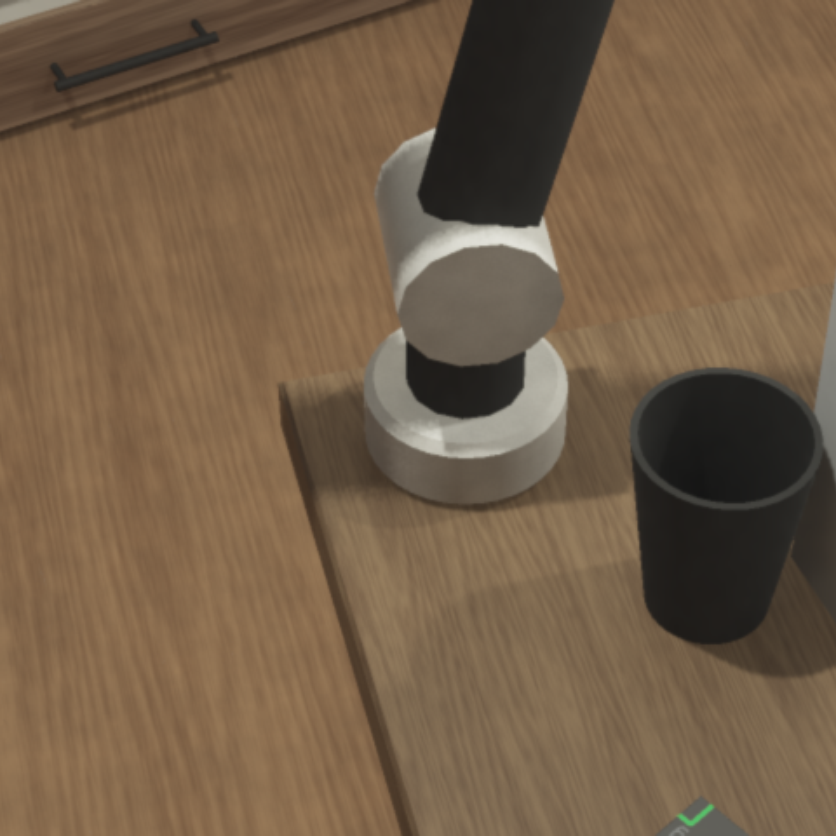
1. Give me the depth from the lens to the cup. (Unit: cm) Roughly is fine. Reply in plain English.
Around 94 cm.
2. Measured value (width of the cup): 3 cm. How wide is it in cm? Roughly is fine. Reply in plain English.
3 cm
